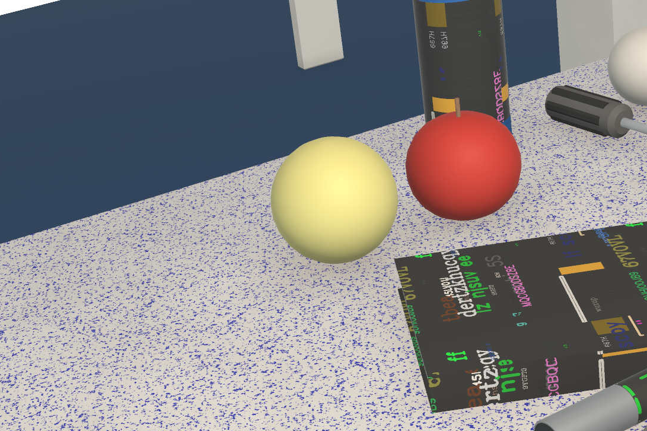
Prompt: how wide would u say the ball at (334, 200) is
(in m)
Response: 0.065

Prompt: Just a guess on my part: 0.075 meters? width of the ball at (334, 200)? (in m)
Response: 0.065

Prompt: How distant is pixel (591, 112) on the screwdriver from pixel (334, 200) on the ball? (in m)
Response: 0.222

